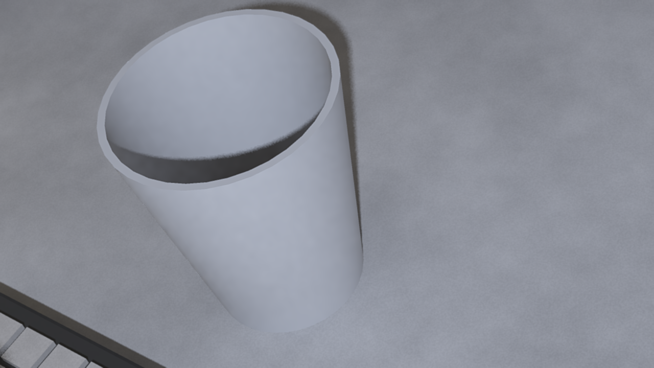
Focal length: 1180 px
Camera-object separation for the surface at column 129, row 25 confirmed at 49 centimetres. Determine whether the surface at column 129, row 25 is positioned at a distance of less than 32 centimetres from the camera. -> no
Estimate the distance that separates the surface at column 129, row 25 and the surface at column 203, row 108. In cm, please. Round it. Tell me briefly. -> Straight line: 14 centimetres.
